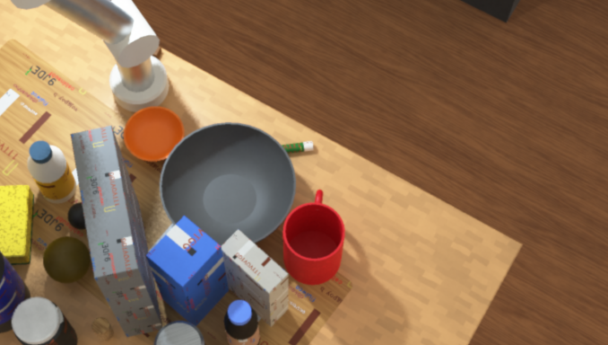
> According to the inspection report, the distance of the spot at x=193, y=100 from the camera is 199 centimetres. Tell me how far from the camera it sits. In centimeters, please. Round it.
199 centimetres.
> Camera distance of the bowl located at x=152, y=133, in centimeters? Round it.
Roughly 196 centimetres.
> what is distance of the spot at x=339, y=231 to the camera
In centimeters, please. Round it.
Roughly 180 centimetres.
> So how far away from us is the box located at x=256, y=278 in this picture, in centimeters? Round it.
Roughly 164 centimetres.
